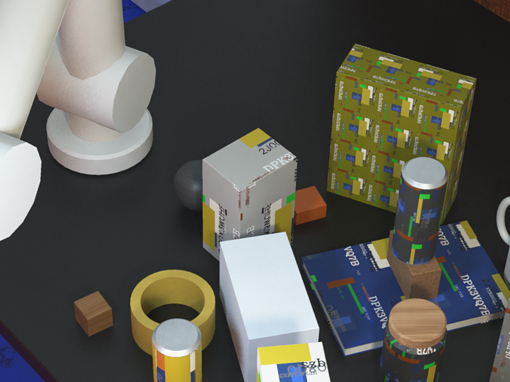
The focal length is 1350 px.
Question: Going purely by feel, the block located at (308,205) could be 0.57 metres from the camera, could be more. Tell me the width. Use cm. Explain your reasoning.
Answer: Depth ≈ 174.7 cm
Edge pixels: (294, 208), (323, 200)
Apparent size = sqrt((323 - 294)^2 + (208 - 200)^2) = 30 px
Real size = depth * apparent size / focal length = 174.7 * 30 / 1350 = 3.9 cm
